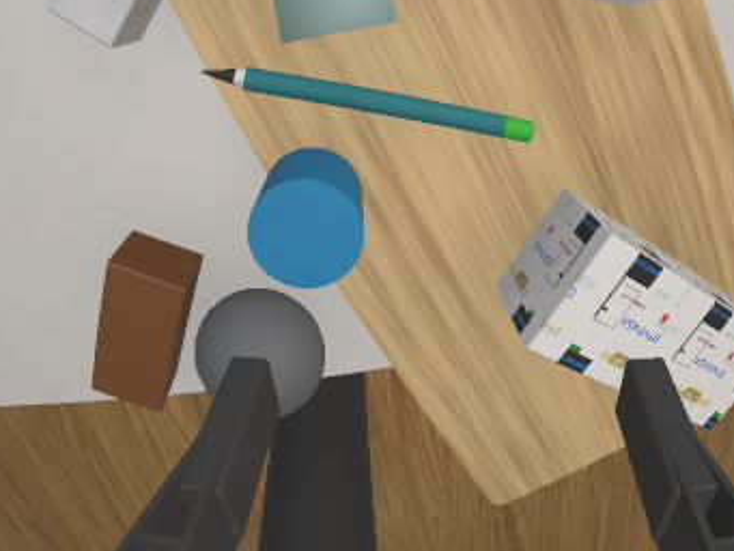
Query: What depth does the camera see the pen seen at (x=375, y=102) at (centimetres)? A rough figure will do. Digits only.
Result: 23
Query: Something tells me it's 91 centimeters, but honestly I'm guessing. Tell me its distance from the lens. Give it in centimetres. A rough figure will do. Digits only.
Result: 23
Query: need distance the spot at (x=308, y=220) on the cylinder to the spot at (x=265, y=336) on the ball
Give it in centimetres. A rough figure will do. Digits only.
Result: 5
